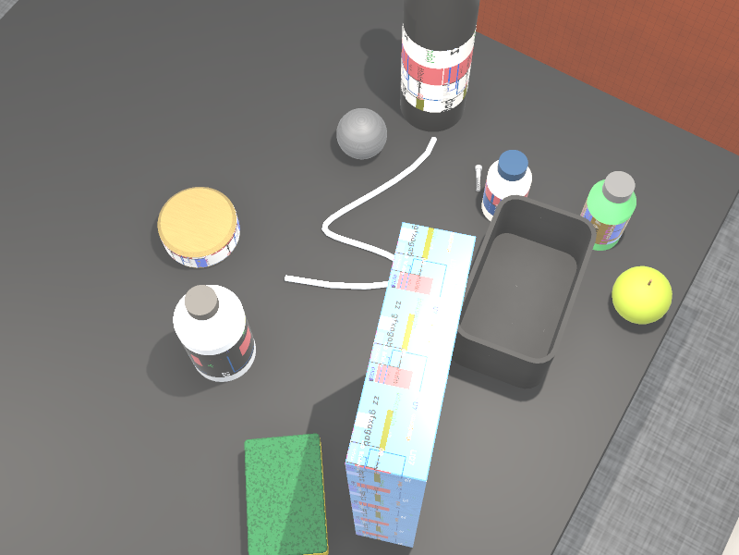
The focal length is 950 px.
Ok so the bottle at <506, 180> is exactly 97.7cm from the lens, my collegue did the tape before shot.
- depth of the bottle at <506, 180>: 97.7cm.
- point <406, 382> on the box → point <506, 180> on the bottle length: 38cm.
